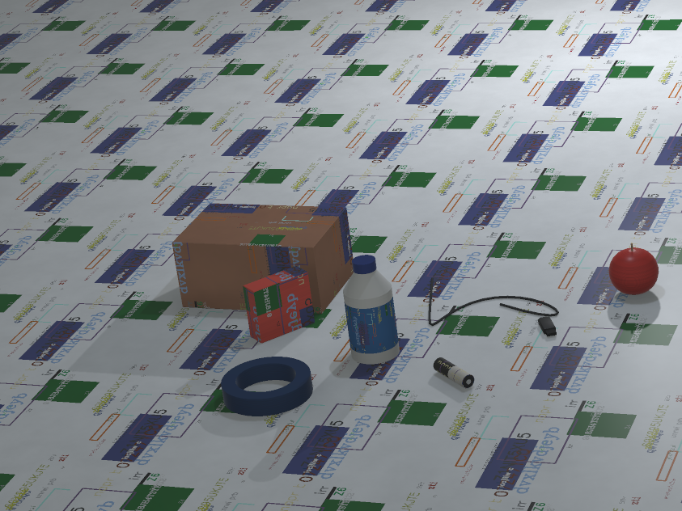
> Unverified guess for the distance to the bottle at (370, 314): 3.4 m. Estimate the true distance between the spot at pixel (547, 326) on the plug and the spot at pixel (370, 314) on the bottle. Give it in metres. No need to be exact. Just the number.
0.2
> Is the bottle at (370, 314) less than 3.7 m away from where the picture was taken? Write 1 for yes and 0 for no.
1
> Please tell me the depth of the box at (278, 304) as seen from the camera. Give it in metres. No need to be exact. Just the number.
2.9
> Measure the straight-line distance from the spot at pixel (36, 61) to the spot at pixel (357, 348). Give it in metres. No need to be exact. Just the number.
1.5
